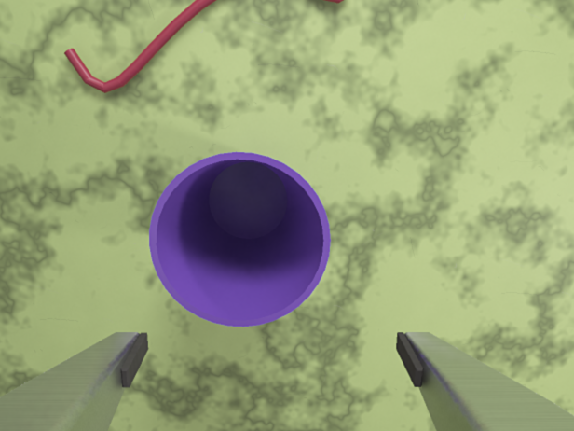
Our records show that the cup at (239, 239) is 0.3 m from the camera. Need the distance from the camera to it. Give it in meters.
It's 0.3 m.
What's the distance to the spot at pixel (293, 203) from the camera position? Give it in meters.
It's 0.278 m away.
